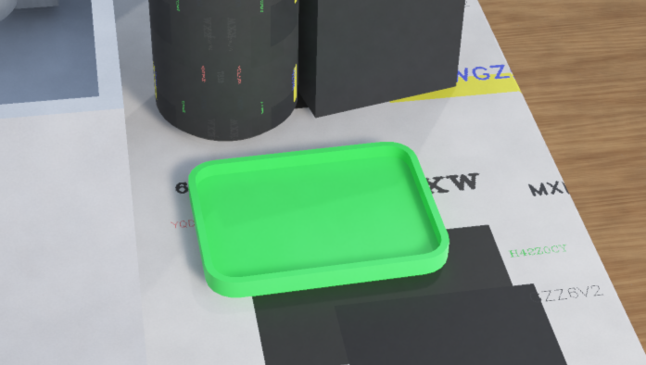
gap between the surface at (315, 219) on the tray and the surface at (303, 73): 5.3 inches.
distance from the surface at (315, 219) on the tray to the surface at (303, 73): 5.3 inches
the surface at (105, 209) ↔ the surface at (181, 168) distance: 10.5 inches
